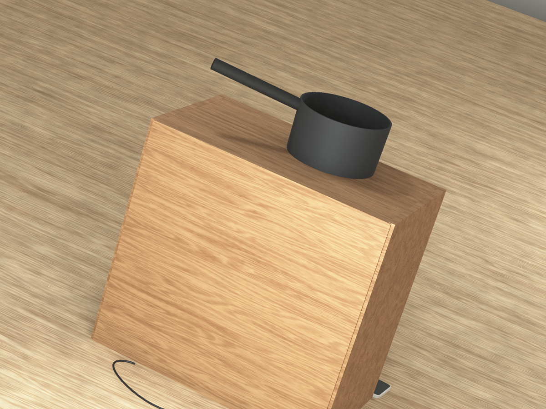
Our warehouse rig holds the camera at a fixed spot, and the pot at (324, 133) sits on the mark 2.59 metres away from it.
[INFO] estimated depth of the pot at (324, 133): 2.59 metres
